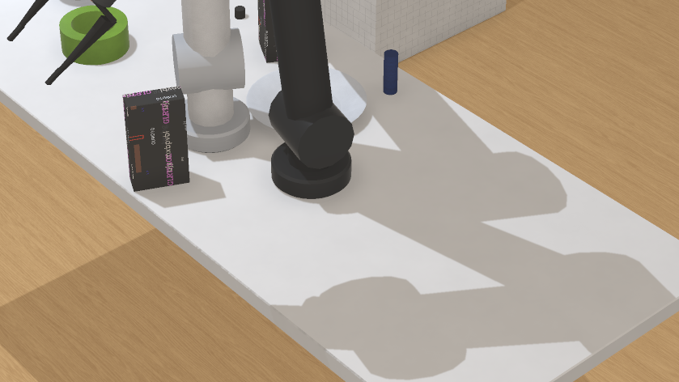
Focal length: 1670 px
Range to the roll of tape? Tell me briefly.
Estimated at 2.81 m.

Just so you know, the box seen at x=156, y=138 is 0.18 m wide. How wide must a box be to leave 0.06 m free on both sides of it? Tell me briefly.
That comes to 0.3 m.

